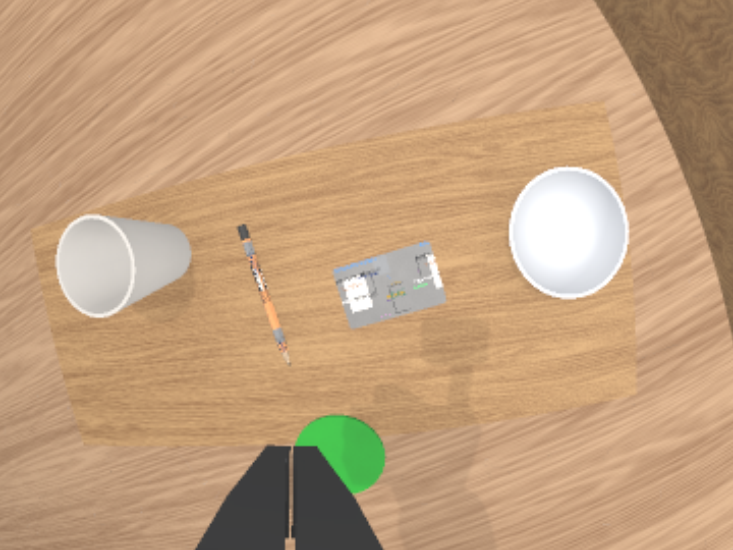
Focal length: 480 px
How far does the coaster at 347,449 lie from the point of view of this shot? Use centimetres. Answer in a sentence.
Its depth is about 42.4 cm.
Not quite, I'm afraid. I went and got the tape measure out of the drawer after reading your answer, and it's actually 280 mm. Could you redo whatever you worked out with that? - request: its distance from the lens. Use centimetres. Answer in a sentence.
It's 28 cm.
